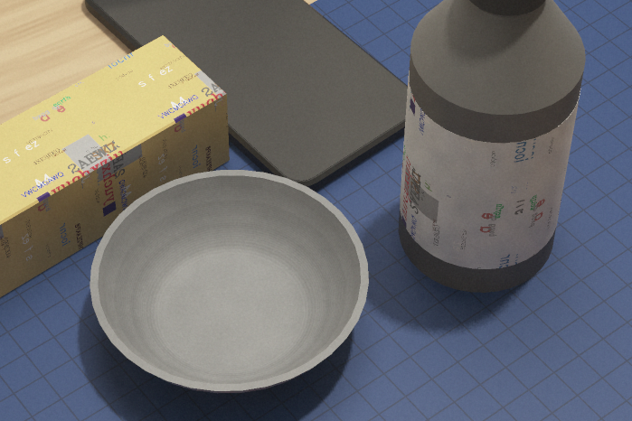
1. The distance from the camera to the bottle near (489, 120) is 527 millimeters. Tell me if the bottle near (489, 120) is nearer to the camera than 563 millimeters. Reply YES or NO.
YES
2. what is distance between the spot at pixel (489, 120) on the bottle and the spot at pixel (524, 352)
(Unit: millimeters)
91 millimeters
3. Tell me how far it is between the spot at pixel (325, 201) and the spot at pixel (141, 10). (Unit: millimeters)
130 millimeters
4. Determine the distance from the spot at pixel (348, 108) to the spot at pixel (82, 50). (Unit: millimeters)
108 millimeters
